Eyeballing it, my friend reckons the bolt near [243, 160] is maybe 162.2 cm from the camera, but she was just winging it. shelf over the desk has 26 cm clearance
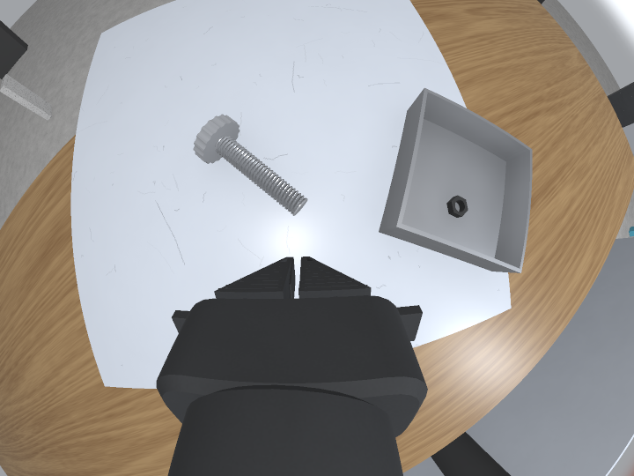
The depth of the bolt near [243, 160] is 17.4 cm.
